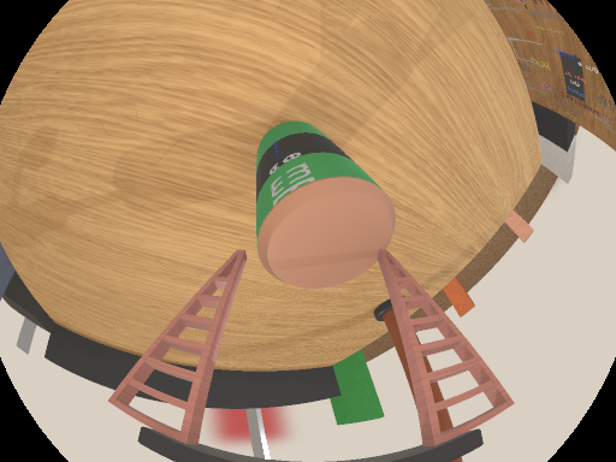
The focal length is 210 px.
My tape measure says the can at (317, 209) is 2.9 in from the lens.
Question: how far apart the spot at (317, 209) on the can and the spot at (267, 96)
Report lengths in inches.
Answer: It comes to 5 in.

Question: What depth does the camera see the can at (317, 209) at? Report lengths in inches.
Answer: According to the information above, 2.9 in.

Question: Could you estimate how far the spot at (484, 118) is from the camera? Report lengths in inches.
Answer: That's 7 in.

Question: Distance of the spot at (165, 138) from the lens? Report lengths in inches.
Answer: That's 5.5 in.

